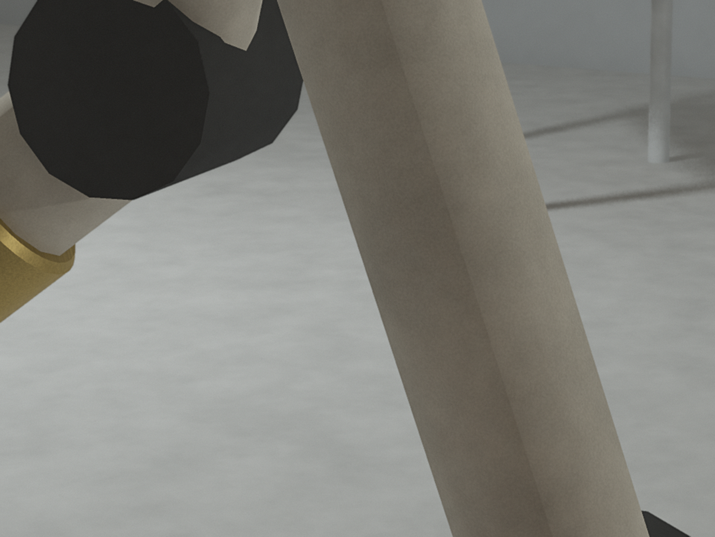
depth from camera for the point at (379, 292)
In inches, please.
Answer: 18.8 inches
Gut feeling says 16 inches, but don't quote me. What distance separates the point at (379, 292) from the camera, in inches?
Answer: 18.8 inches
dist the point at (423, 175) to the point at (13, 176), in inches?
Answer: 6.7 inches
